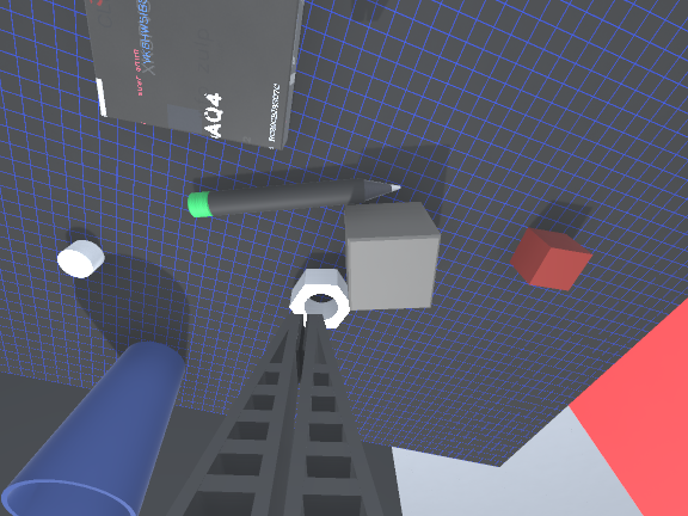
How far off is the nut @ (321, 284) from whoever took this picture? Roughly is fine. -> 23 centimetres
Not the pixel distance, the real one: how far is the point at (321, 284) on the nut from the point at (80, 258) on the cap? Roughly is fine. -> 16 centimetres
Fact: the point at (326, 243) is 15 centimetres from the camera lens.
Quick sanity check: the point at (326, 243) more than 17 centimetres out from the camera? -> nope
